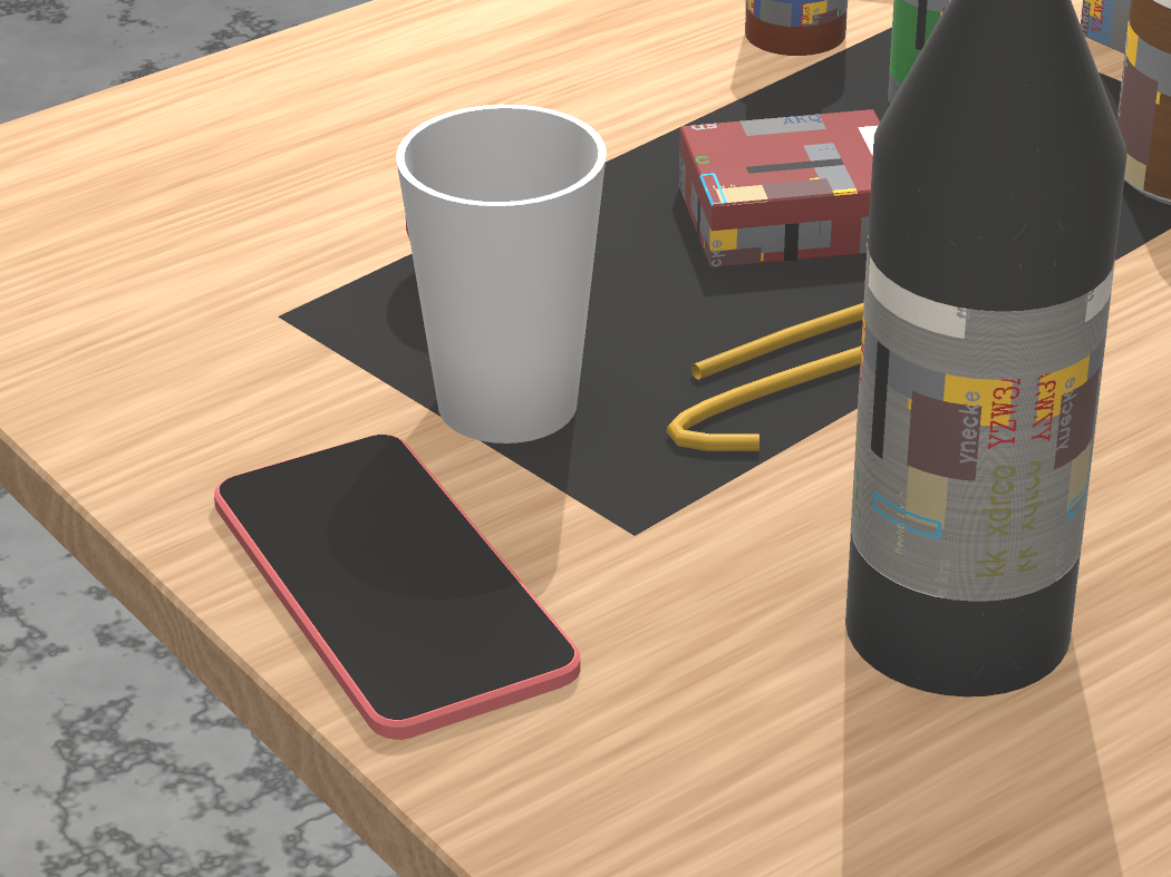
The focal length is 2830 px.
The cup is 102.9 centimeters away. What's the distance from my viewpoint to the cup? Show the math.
Distance = 102.9 cm (given)
So the depth is 102.9 cm.
